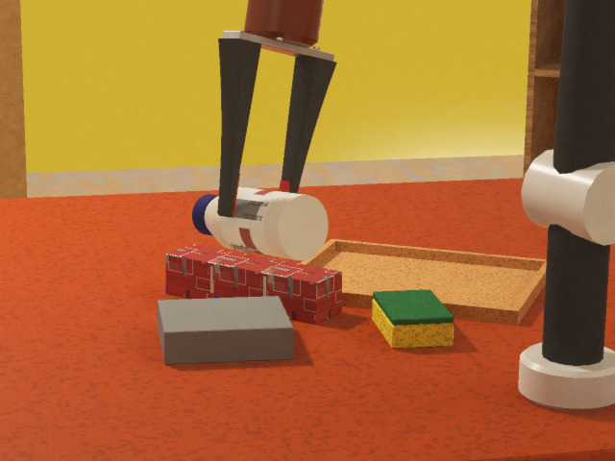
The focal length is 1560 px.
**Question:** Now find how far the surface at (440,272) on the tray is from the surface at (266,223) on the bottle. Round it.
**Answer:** 0.65 m.

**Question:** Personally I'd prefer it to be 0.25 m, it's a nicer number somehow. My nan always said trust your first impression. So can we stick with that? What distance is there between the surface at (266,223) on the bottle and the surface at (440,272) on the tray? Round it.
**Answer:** 0.65 m.

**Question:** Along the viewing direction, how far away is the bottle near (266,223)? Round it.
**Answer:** 1.06 m.

